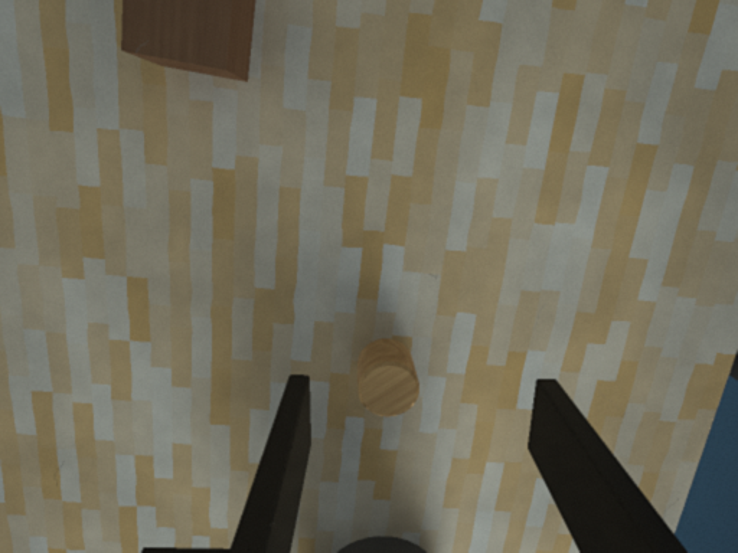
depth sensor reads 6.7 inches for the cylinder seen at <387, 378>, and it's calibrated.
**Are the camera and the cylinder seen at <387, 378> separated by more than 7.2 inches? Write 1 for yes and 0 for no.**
0

